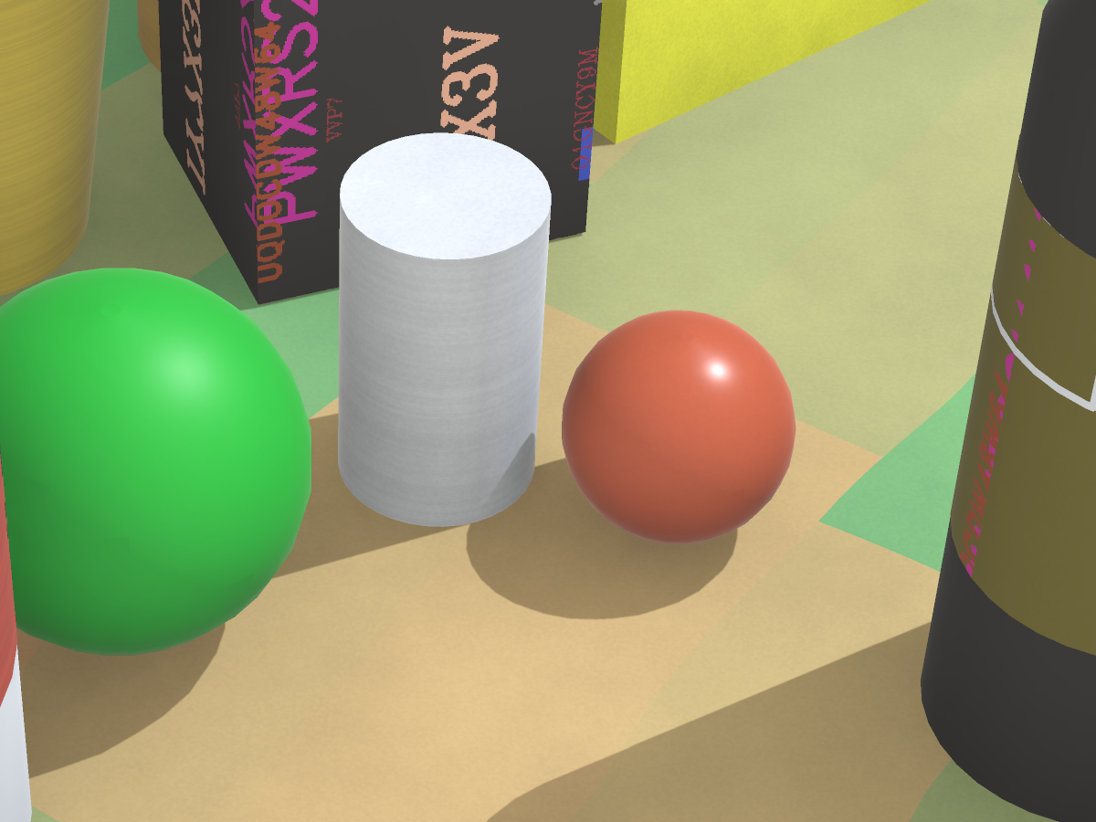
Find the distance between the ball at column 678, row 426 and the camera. approximately 0.542 meters
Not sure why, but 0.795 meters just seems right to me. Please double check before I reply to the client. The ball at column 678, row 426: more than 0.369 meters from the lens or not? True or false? true
